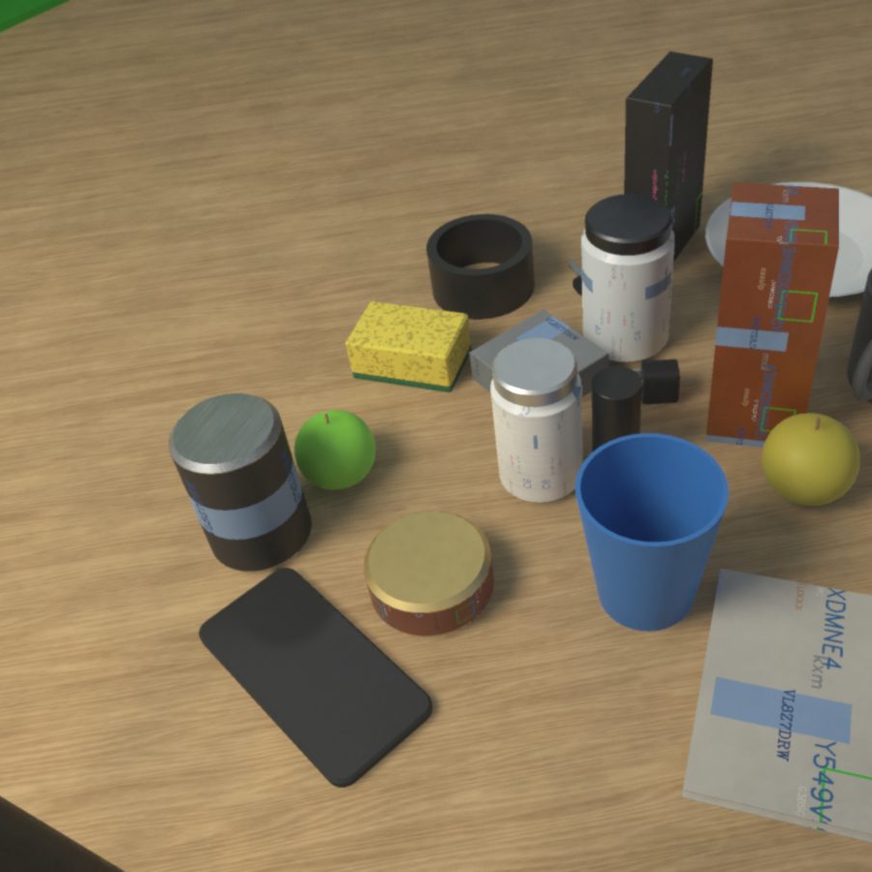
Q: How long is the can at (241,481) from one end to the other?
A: I make the can at (241,481) about 12.5 cm.
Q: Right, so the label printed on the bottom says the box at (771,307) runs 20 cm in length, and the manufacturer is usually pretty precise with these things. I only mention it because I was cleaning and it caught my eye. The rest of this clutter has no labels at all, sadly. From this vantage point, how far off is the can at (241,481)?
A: The camera is 67.6 cm from the can at (241,481).
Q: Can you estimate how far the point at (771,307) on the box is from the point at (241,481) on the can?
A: It comes to 37.6 cm.
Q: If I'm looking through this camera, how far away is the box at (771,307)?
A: 69.8 cm from the camera.
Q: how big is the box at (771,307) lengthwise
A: According to the information above, 20 cm.
